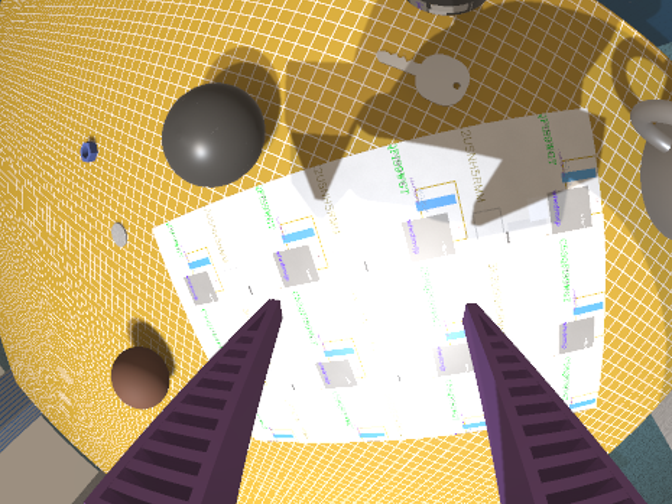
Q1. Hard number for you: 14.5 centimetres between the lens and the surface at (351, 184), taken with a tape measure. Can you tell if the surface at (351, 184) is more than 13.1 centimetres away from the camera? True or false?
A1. True

